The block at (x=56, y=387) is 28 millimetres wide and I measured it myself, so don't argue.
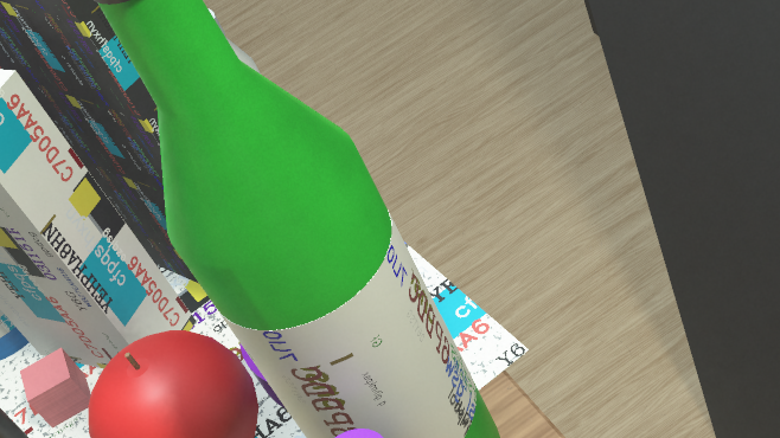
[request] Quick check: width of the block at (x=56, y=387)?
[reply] 28 millimetres
